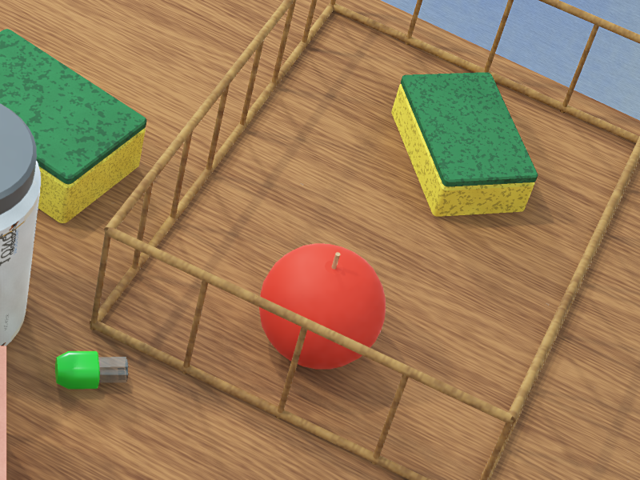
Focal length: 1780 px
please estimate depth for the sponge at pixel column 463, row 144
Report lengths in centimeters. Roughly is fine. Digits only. 105
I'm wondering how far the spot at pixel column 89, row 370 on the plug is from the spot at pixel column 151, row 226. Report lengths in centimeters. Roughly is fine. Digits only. 12
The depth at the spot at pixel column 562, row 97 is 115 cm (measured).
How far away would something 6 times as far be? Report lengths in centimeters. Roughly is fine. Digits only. 690
